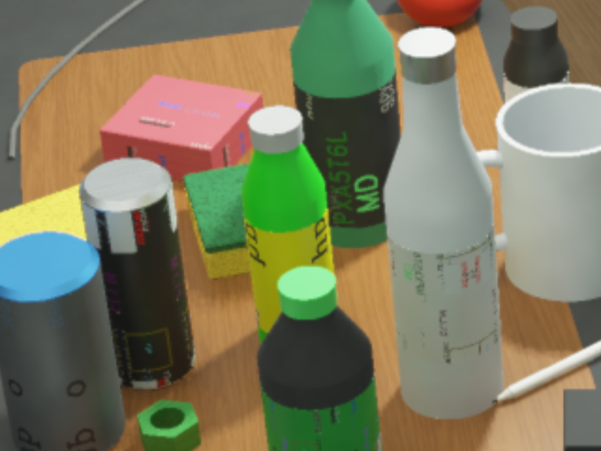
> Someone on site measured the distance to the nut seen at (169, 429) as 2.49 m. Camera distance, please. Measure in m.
2.49 m
